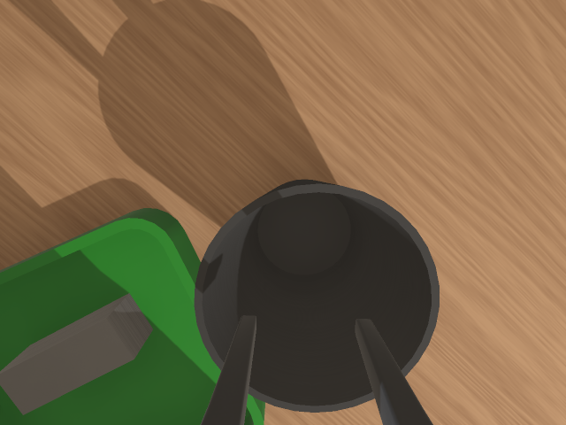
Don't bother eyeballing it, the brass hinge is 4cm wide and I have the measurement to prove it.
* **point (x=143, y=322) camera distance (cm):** 27
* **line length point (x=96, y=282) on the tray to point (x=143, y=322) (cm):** 4
